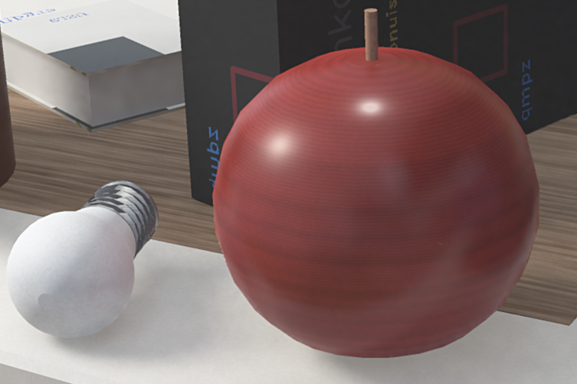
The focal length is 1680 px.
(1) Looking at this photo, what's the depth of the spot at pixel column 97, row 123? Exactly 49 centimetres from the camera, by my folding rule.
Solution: 49 centimetres.
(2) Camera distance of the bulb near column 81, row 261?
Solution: 35.2 centimetres.
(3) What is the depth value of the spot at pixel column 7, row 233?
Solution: 42.2 centimetres.
